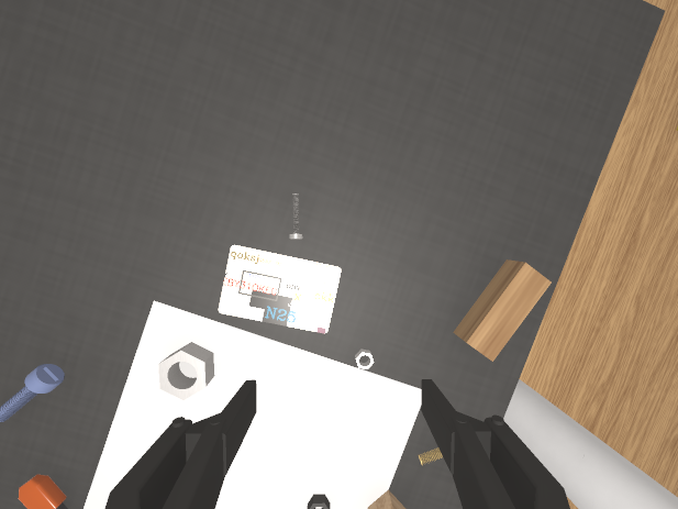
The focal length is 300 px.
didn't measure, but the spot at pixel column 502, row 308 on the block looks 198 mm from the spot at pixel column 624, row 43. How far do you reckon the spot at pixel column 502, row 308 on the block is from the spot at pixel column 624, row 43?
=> 230 mm
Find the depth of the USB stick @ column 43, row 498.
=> 222 mm
